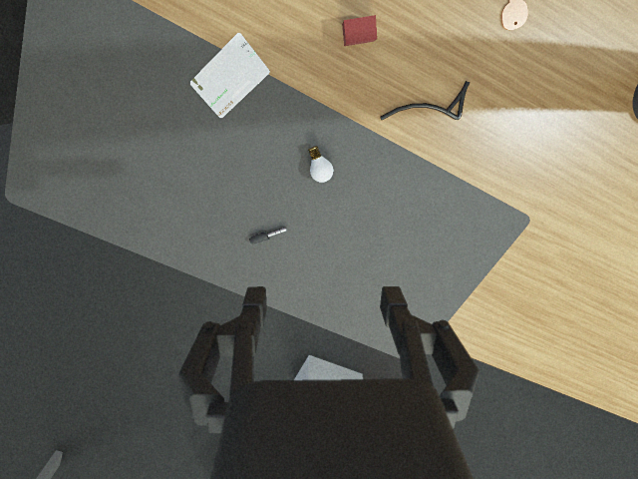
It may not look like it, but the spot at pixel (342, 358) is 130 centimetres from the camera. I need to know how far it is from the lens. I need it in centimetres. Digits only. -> 130
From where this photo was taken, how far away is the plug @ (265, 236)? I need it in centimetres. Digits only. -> 37.3
